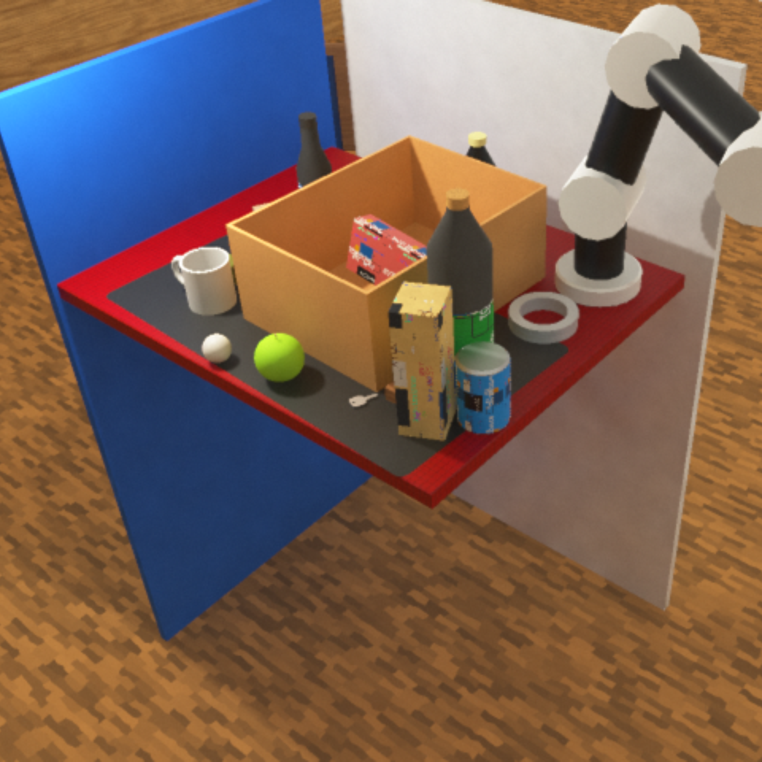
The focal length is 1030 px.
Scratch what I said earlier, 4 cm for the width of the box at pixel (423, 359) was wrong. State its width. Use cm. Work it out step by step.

Depth ≈ 135.8 cm
Edge pixels: (393, 363), (453, 360)
Size in the image = √((453 - 393)² + (363 - 360)²) = 60 px
Physical size = depth · size in the image / focal length = 135.8 · 60 / 1030 = 7.9 cm
